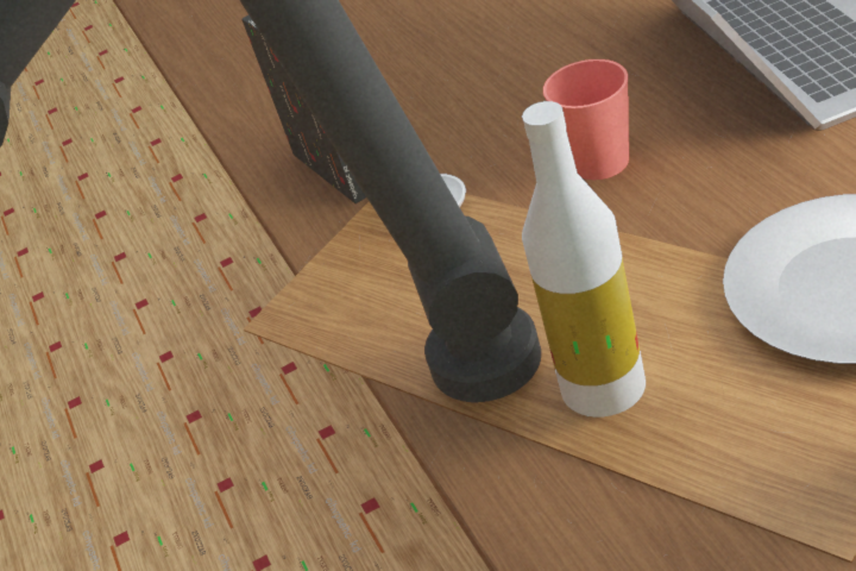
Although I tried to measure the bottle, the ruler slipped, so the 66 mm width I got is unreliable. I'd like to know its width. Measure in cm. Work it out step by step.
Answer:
Distance ≈ 101.6 cm
Edge pixels: (531, 270), (619, 247)
Span in pixels = √((619 - 531)² + (270 - 247)²) = 91 px
Focal length ≈ 1260 px
Physical span = distance · span in pixels / focal length = 101.6 · 91 / 1260 = 7.3 cm
